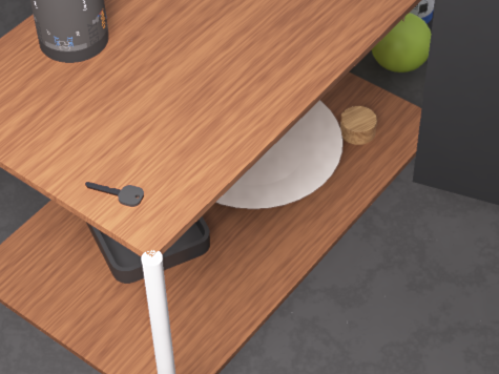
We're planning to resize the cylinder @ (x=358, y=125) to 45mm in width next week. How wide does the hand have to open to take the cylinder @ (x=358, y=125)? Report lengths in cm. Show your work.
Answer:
Depth ≈ 138.6 cm
Edge pixels: (340, 125), (375, 125)
Size in pixels = 375 − 340 = 35 px
Focal length ≈ 1180 px
True size = depth × size in pixels / focal length = 138.6 × 35 / 1180 = 4.1 cm
